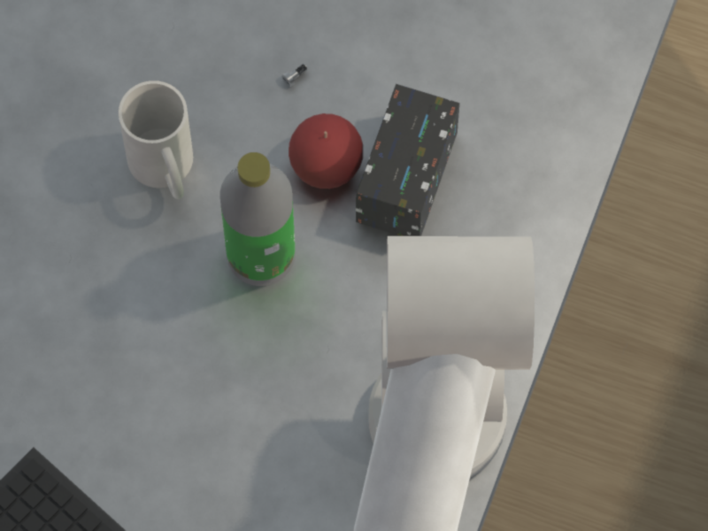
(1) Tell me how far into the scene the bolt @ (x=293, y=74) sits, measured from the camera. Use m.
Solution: 2.84
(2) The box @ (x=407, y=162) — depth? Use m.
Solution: 2.73
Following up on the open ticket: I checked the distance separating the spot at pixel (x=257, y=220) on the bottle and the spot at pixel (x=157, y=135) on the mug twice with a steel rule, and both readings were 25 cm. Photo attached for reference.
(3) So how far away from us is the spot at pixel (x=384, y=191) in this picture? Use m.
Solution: 2.77
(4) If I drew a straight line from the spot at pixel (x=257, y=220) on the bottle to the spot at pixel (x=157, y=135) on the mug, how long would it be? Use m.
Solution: 0.25
